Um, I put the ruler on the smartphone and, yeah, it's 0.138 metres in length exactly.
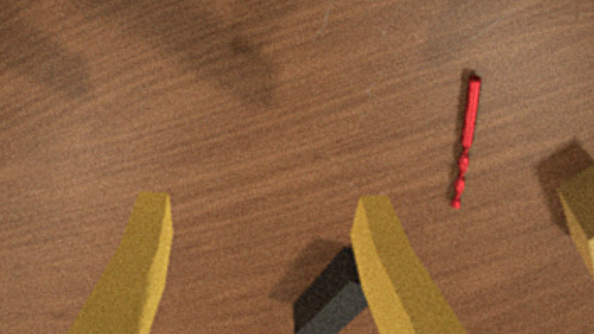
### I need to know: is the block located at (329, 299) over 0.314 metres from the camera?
No.

